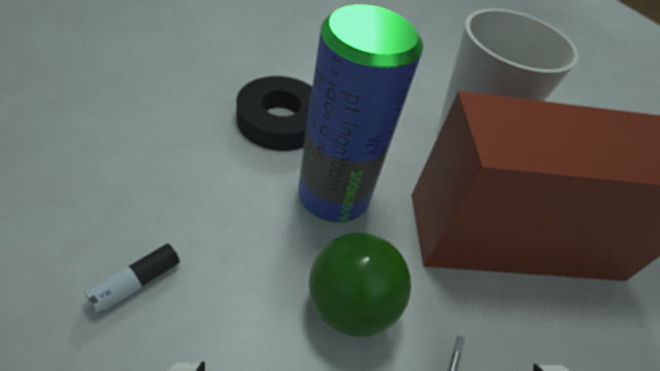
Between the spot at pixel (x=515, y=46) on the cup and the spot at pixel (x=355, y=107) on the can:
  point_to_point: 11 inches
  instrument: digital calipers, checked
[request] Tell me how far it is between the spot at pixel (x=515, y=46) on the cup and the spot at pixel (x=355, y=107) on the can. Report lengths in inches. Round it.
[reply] 11 inches
